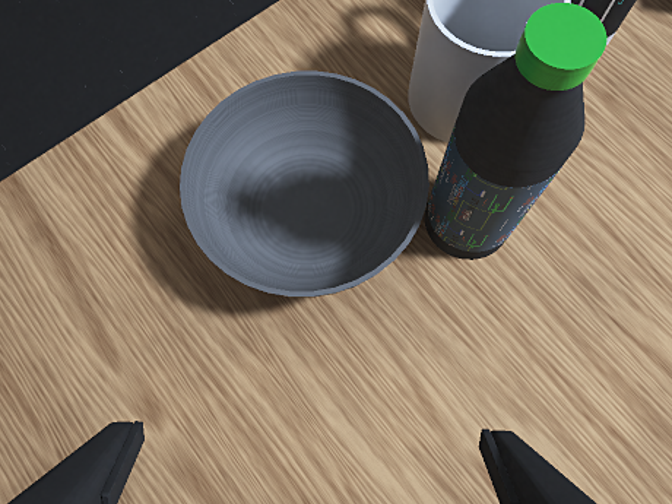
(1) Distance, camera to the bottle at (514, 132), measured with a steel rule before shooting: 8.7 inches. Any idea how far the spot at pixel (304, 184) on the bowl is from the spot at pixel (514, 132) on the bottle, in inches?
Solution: 5.8
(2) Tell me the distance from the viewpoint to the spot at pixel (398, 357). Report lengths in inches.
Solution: 12.3
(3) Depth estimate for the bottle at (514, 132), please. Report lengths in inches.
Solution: 8.7
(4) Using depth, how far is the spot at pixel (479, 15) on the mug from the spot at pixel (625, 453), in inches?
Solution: 9.9
